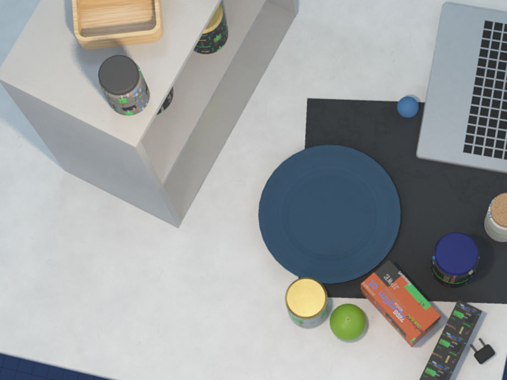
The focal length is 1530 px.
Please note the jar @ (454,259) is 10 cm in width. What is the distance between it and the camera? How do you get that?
True span ≈ 10.0 cm (as stated)
Edge pixels: (432, 253), (477, 266)
Apparent span = √((477 - 432)² + (266 - 253)²) = 47 px
Depth = focal length × true span / apparent span = 1530 × 10.0 / 47 = 325.5 cm
